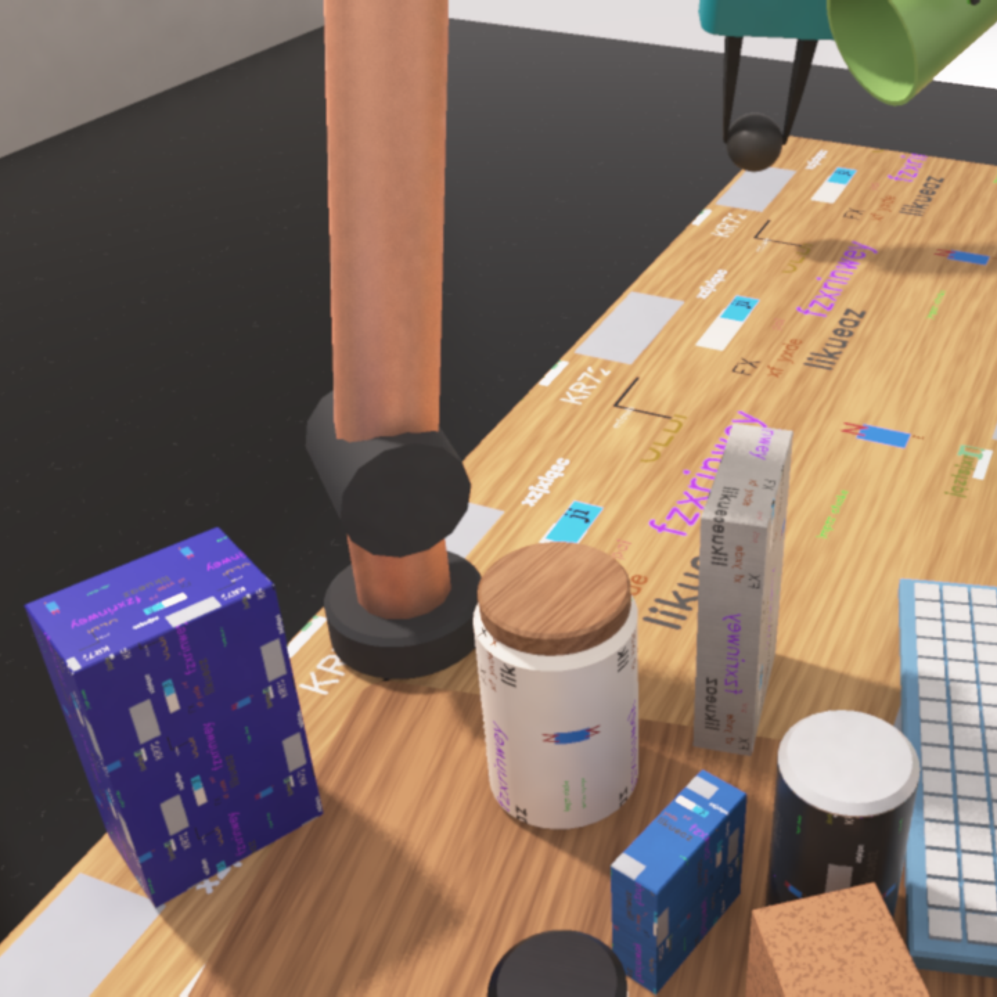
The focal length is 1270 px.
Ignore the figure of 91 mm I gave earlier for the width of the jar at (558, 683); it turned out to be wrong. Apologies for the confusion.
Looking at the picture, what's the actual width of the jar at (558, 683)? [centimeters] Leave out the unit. 8.1
